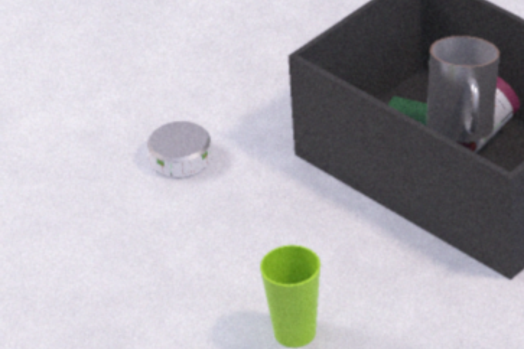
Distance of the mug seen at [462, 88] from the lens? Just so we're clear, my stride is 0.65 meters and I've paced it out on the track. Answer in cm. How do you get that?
Actual span ≈ 8.5 cm
Opposite edges: (429, 86), (495, 91)
Apparent span = sqrt((495 - 429)^2 + (91 - 86)^2) = 66 px
Focal length ≈ 2470 px
Depth = focal length * actual span / apparent span = 2470 * 8.5 / 66 = 318.1 cm
